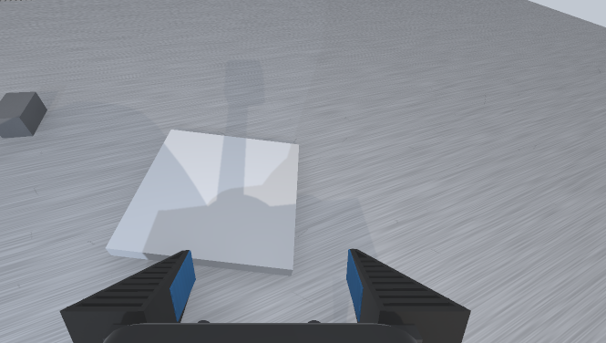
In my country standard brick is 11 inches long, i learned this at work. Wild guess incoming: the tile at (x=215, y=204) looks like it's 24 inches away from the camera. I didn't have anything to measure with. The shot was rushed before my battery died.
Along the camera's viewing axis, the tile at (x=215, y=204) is 6.3 inches out.
